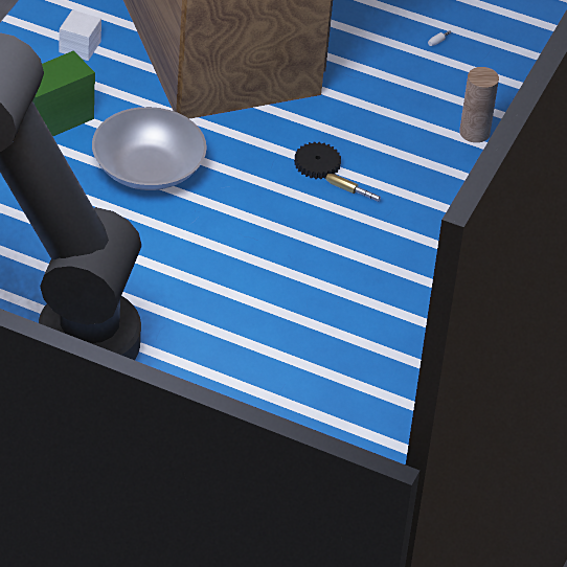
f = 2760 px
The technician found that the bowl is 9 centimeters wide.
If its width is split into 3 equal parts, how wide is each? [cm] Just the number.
3
